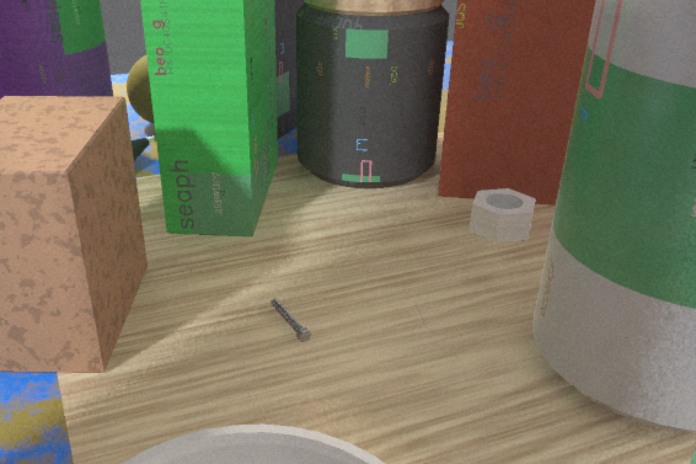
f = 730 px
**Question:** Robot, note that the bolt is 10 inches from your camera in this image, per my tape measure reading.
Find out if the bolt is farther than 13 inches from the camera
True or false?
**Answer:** false

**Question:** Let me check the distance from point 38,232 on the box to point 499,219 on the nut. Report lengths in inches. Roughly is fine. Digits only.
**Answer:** 7

